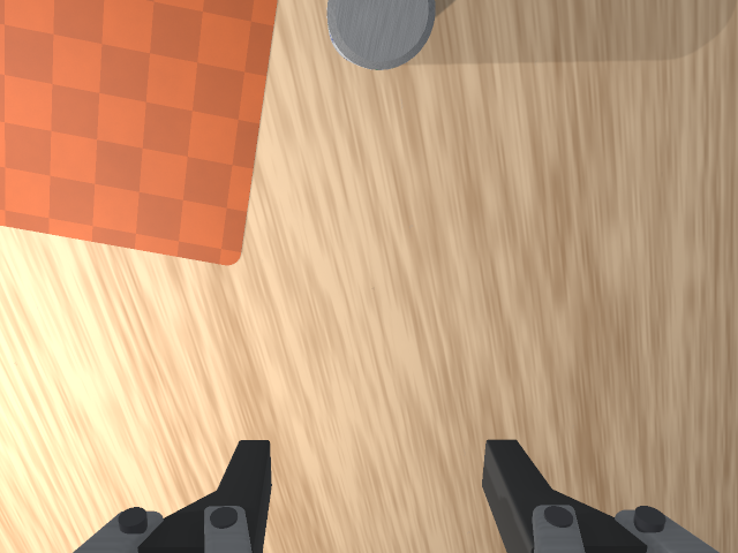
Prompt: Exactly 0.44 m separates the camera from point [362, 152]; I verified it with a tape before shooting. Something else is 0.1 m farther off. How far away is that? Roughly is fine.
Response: 0.54 m

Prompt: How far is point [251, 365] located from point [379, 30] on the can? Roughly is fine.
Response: 0.3 m

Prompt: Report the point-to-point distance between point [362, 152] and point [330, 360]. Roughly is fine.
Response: 0.17 m

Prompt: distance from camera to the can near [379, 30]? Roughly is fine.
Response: 0.29 m

